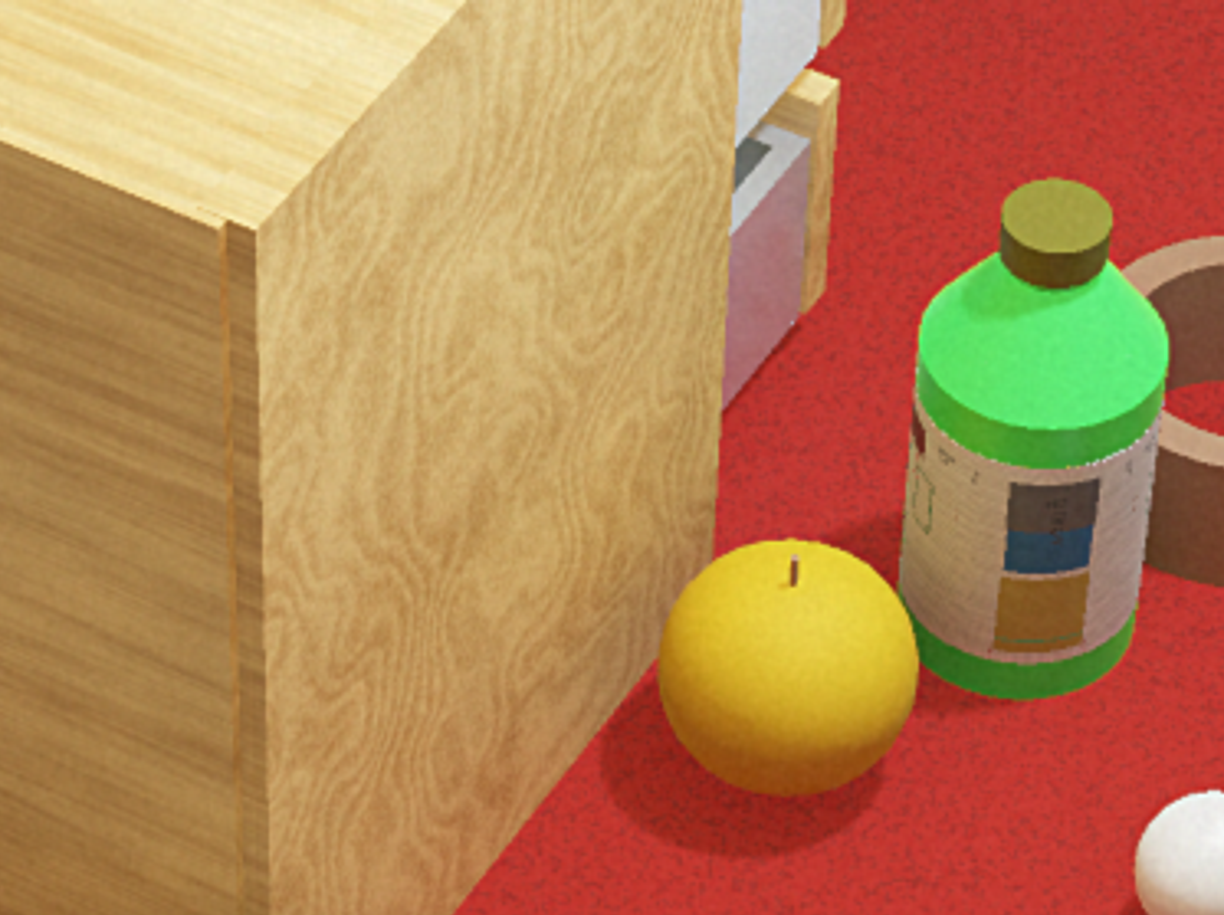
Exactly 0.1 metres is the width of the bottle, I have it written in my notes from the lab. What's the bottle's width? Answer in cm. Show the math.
True size = 10.0 cm (from the question)
No estimate is needed, so the answer is 10.0 cm.
